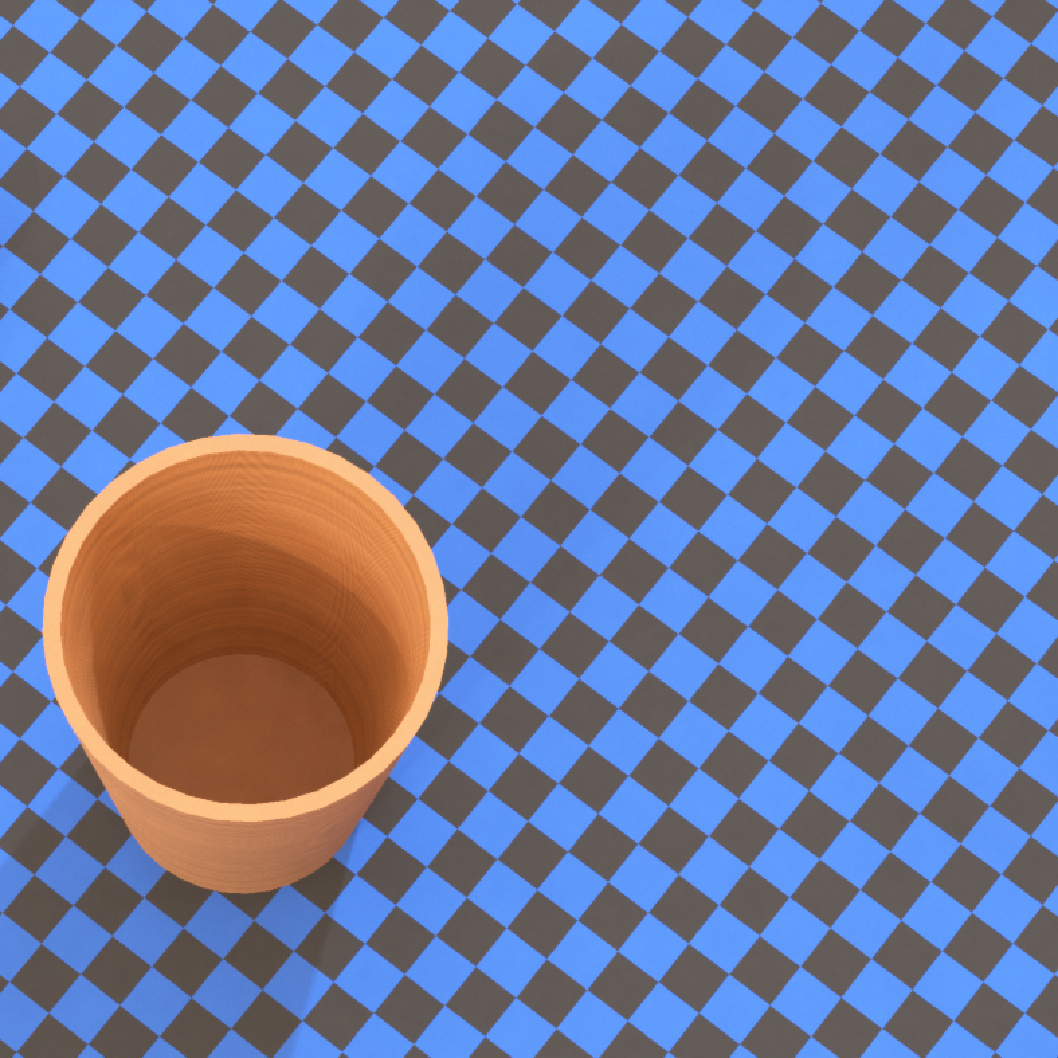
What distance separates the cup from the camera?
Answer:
Approx. 91.5 cm.
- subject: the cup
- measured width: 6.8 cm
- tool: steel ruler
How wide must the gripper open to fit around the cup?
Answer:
6.8 cm.
